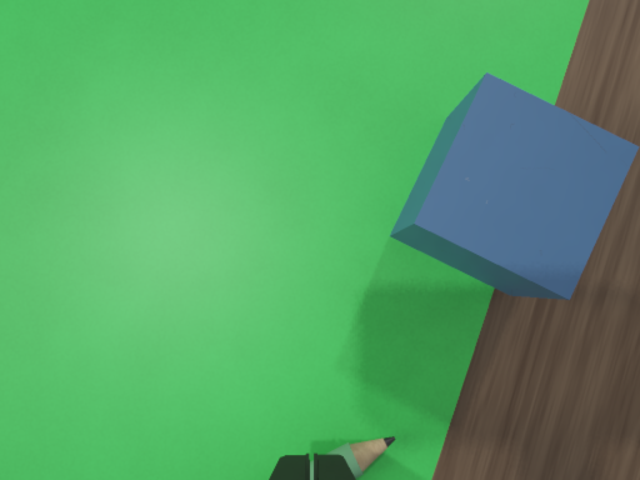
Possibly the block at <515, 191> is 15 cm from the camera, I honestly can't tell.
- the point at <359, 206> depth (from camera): 15 cm
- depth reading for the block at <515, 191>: 12 cm
